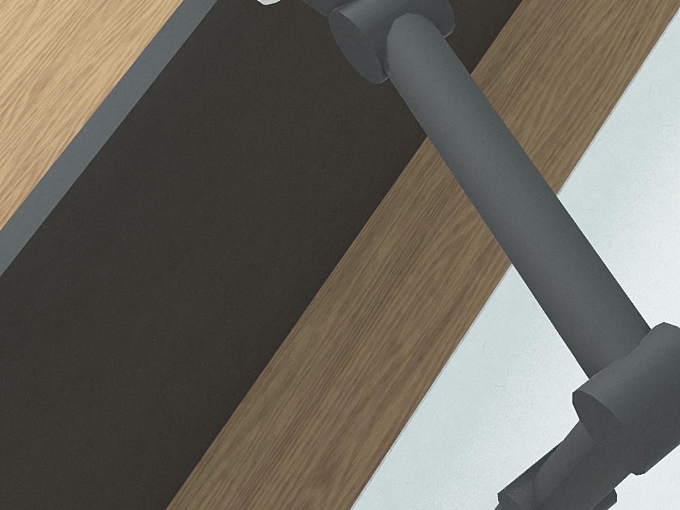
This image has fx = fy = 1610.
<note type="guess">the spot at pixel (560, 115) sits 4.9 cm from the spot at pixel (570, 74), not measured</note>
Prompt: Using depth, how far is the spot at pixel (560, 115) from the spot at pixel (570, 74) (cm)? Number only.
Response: 6

